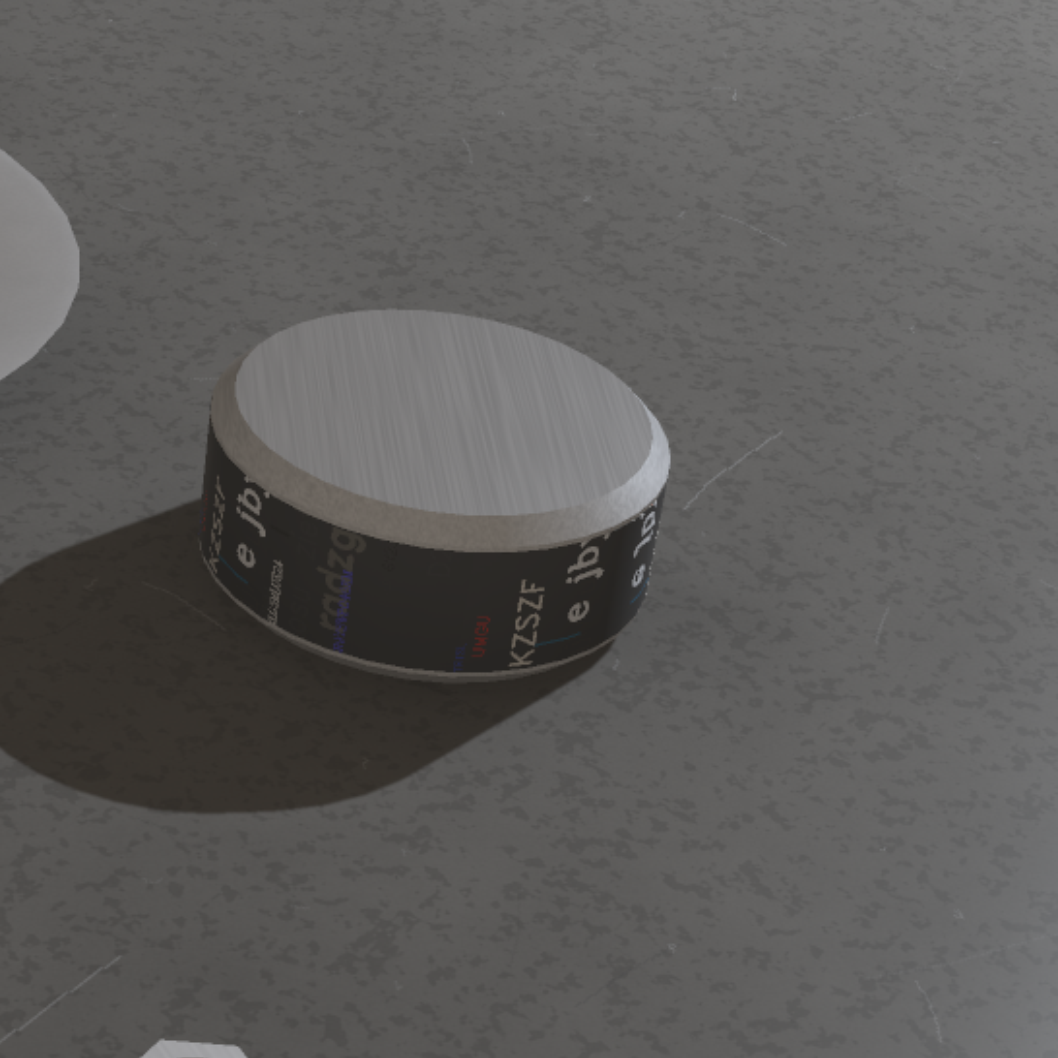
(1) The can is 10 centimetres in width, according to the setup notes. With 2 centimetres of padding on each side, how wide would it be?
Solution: 14 centimetres
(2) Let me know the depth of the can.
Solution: ~65 centimetres
